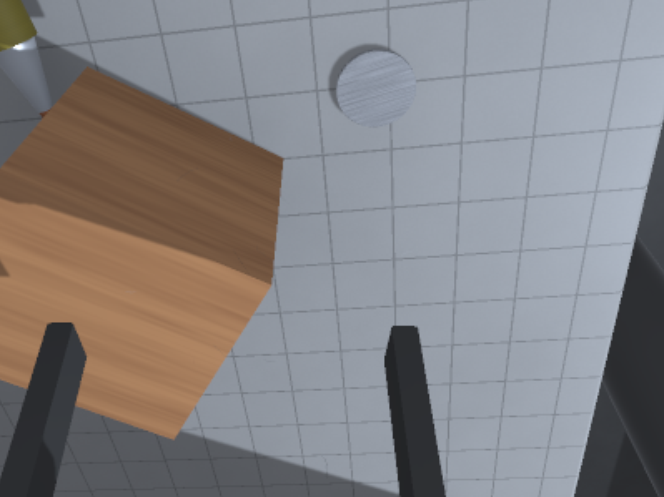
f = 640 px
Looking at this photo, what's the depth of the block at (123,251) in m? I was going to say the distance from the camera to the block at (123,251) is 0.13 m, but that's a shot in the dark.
0.14 m

